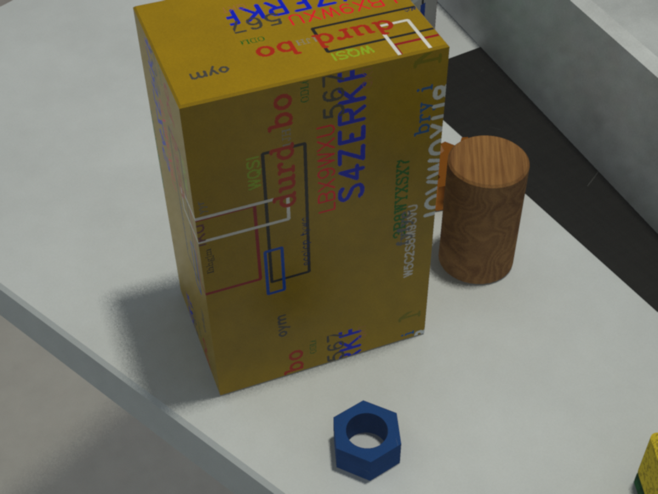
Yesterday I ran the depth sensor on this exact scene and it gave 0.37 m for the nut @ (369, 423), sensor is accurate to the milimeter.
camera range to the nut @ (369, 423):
0.37 m
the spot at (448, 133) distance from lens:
0.503 m
